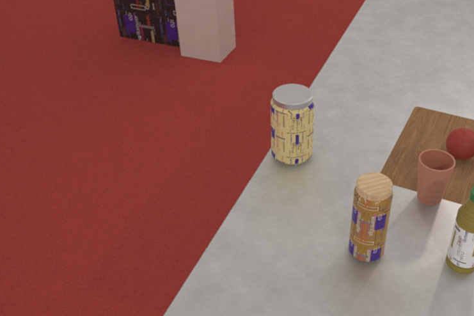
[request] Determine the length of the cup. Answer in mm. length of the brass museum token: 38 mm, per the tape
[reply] Approx. 104 mm
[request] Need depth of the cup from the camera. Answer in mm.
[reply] Approx. 987 mm
